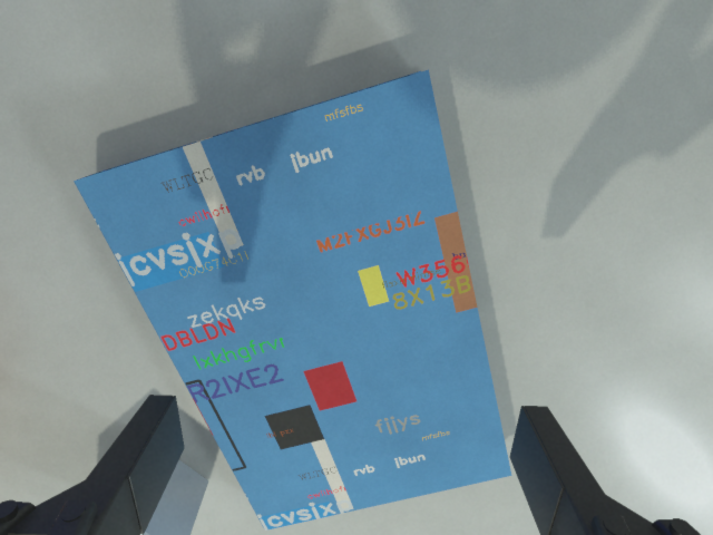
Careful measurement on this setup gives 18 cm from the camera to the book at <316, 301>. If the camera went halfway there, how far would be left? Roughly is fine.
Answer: 9 cm.
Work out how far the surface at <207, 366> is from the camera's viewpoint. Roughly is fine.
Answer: 19 cm.
